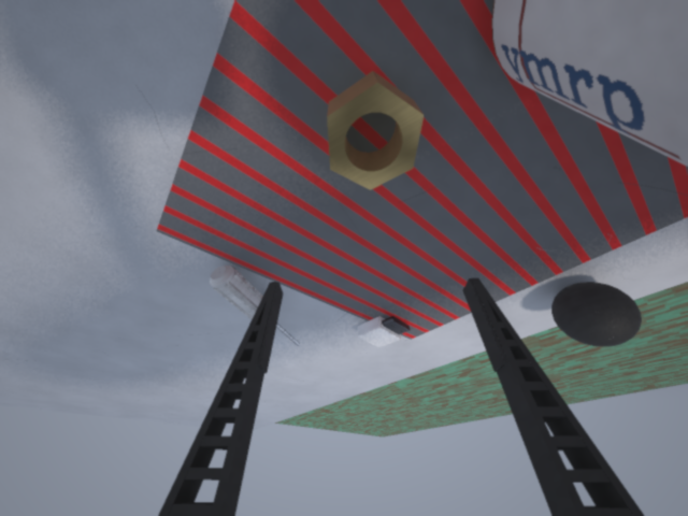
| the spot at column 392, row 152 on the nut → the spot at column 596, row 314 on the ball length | 0.165 metres |
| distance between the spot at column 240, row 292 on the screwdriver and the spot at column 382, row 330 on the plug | 0.114 metres |
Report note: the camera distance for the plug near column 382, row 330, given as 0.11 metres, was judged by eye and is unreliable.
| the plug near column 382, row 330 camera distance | 0.204 metres |
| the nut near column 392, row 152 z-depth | 0.097 metres |
